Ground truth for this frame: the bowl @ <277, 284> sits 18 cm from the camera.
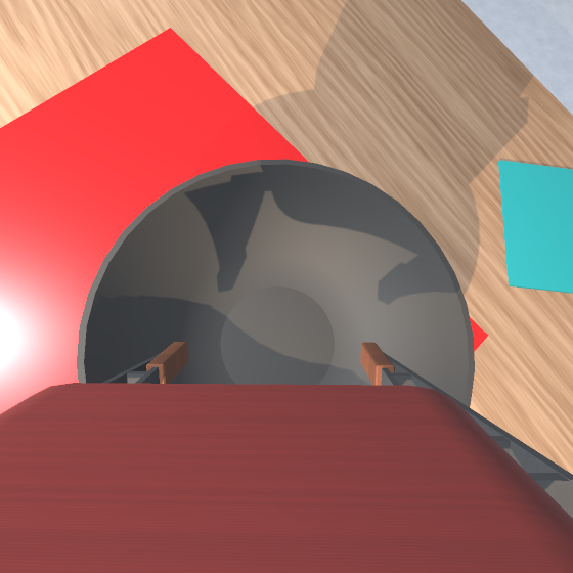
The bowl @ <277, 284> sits 18 cm from the camera.
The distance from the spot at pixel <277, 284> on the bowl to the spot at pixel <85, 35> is 21.6 cm.
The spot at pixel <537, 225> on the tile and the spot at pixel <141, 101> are 26.4 cm apart.
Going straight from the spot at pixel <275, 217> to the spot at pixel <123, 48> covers 17 cm.
